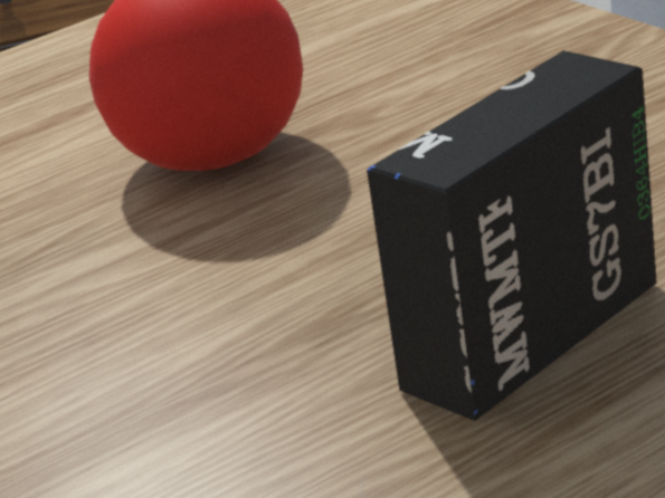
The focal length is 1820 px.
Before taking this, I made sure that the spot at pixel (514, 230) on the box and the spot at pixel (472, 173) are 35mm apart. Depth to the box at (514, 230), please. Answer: 639mm
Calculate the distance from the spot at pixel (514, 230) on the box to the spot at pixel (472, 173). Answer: 35mm
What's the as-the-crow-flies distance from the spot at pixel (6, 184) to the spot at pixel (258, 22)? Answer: 158mm
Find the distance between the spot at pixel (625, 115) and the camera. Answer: 671mm
